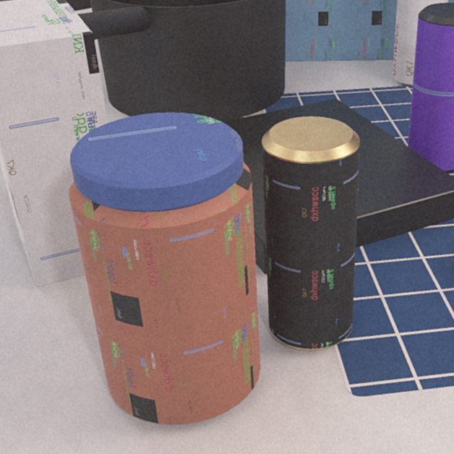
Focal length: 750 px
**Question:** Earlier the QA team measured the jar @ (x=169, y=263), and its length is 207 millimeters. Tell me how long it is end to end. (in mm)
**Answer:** 207 millimeters

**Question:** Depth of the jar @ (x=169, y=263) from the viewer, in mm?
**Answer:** 431 millimeters

